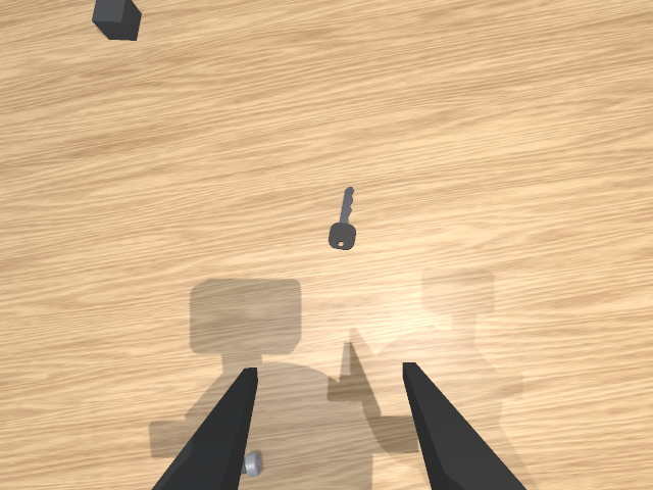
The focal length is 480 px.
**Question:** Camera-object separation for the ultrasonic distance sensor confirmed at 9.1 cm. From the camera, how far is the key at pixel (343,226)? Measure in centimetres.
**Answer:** 35.9 cm

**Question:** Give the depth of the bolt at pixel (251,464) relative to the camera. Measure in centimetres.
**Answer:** 32.4 cm

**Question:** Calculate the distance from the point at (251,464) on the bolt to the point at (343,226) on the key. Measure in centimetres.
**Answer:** 18 cm

